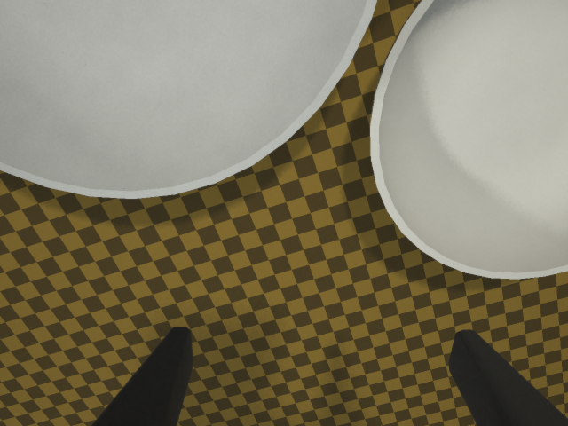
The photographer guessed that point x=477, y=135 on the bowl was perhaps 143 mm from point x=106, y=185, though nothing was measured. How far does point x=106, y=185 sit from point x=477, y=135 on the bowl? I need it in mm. 149 mm
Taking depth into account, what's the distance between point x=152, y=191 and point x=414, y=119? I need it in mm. 106 mm
